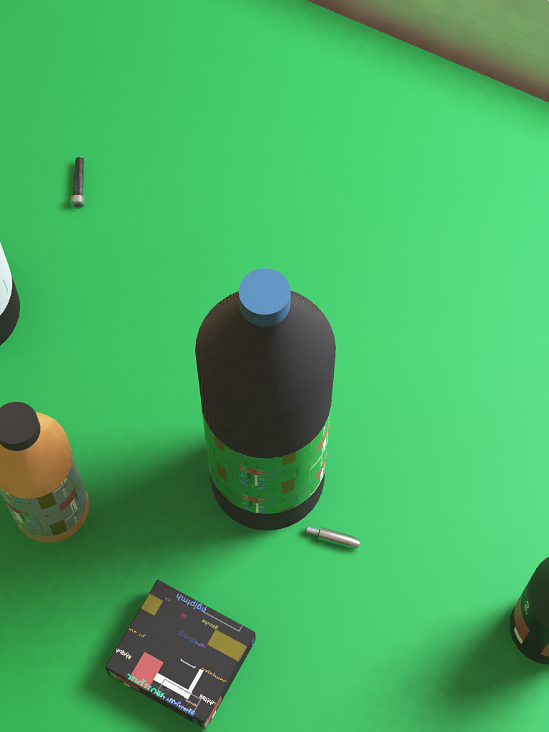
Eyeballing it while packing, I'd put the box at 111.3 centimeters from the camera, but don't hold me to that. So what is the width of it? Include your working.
Distance ≈ 104.6 cm
Edges: (130, 624), (232, 681)
Size in the image = sqrt((232 - 130)^2 + (681 - 624)^2) = 117 px
Focal length ≈ 1470 px
Real size = distance * size in the image / focal length = 104.6 * 117 / 1470 = 8.3 cm
